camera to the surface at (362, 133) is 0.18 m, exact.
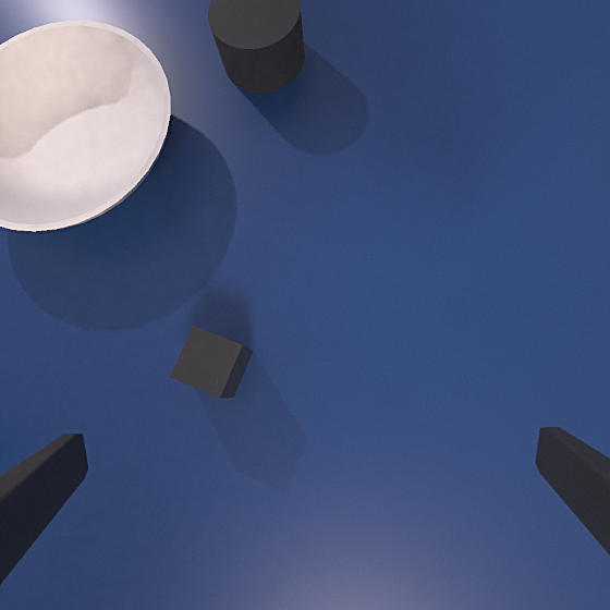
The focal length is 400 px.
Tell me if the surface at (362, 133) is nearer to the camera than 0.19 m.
Yes
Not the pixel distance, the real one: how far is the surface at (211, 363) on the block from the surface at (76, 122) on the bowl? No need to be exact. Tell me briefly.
Straight line: 0.14 m.
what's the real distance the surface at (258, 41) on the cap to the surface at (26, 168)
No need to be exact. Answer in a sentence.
It comes to 0.12 m.
